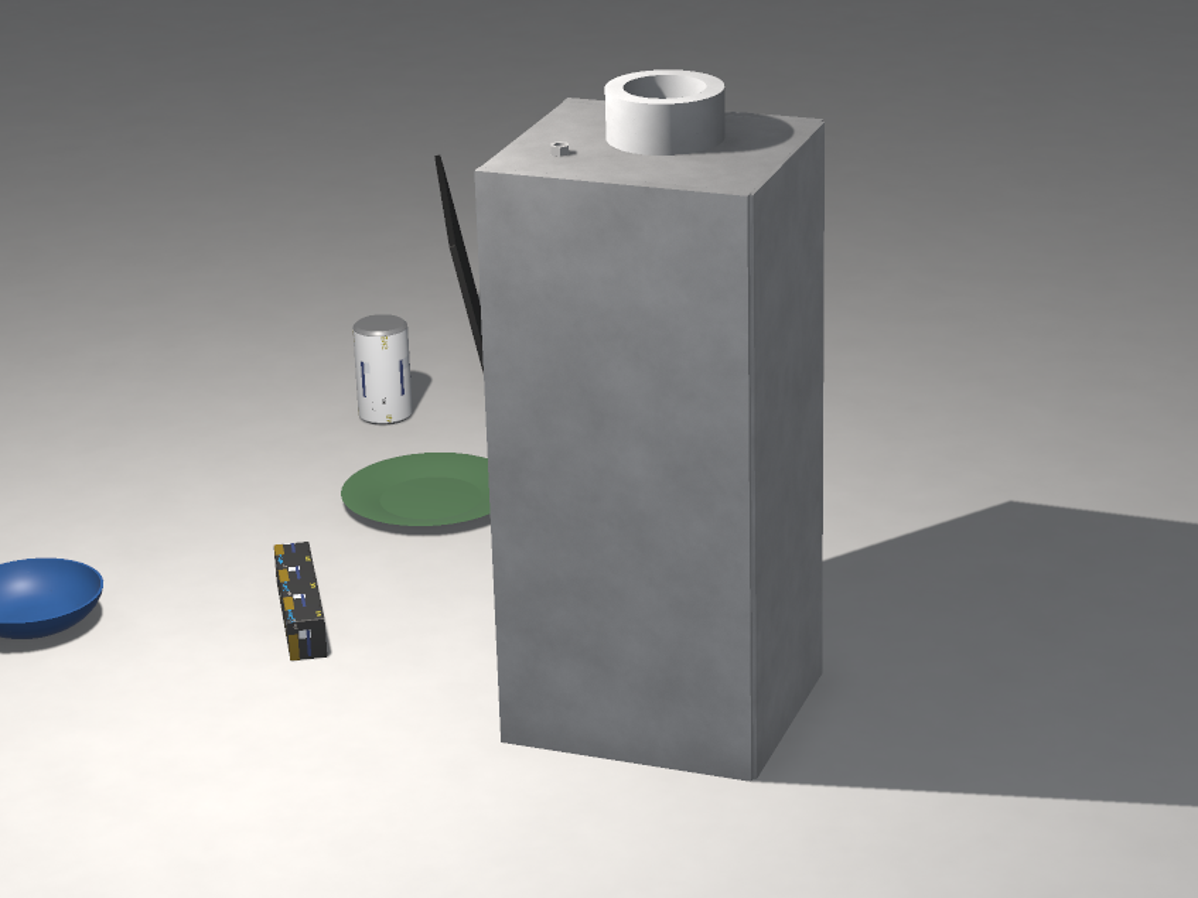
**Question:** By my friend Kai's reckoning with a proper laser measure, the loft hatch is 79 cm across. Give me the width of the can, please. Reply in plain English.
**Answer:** Close to 6 cm.

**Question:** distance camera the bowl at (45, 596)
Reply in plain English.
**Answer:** Somewhere near 308 cm.

